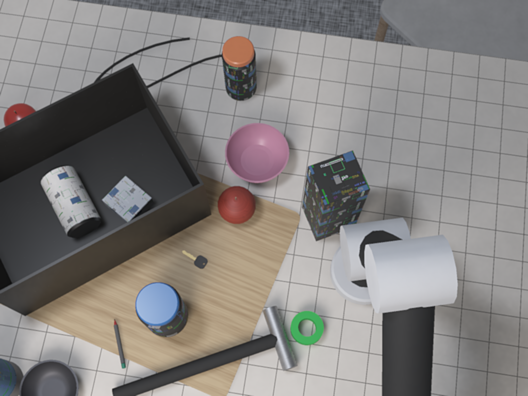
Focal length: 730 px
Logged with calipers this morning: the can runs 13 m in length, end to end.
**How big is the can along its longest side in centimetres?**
About 13 centimeters, going by the photo. Is 13 m a typo?

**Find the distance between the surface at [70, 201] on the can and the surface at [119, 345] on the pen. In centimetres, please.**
27 centimeters

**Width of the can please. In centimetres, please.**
6 centimeters

